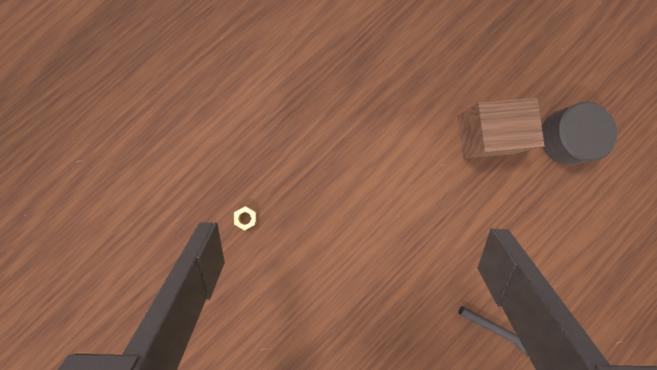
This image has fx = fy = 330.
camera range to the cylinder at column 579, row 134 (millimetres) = 211
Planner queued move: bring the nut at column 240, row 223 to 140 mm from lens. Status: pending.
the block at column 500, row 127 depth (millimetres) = 200
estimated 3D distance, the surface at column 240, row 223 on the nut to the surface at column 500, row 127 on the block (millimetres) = 171
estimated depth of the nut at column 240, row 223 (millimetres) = 210
